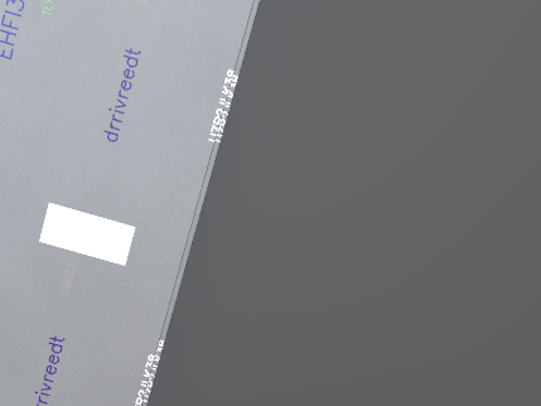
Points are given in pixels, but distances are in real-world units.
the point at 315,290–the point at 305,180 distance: 2.4 cm.
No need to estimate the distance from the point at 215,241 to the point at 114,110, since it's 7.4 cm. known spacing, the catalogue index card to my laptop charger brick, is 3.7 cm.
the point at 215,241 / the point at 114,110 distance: 7.4 cm.
